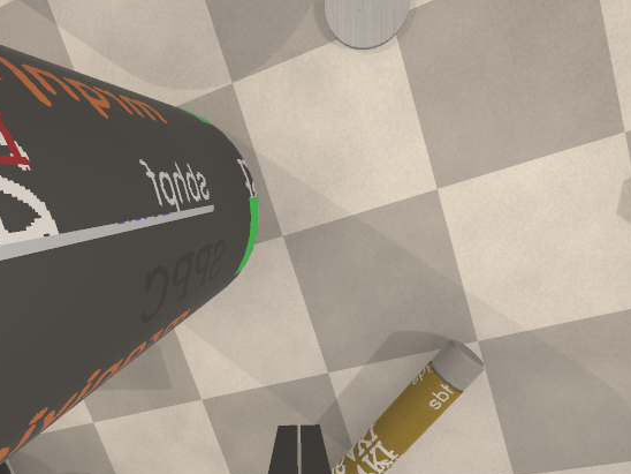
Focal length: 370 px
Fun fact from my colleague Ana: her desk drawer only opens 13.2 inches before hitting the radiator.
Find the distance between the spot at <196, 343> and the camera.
5.3 inches.
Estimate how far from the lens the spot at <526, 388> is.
4.7 inches.
